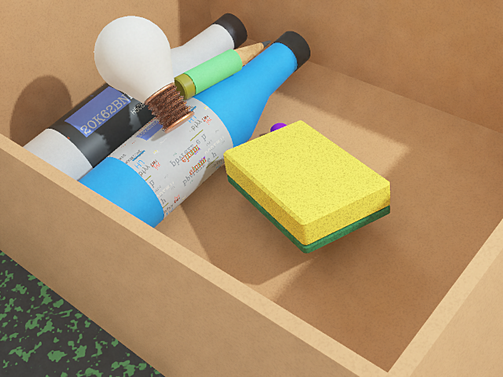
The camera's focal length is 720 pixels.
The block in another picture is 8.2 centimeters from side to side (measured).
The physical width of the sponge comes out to 7.1 centimeters.
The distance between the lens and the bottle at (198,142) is 51 centimeters.
